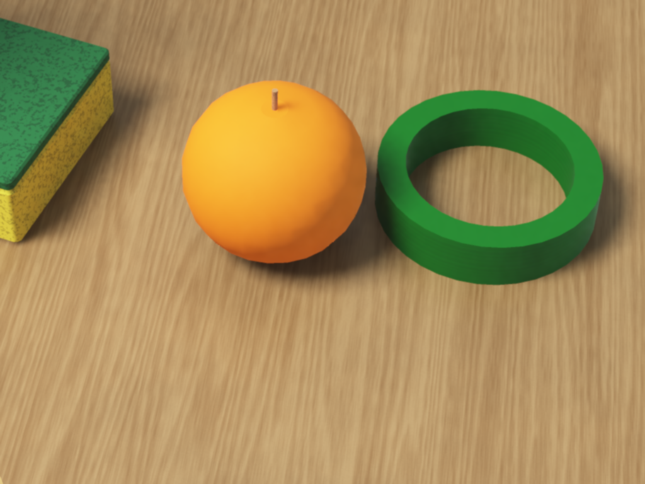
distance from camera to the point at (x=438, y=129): 31.5 inches.
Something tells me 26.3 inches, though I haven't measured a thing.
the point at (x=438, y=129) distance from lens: 31.5 inches.
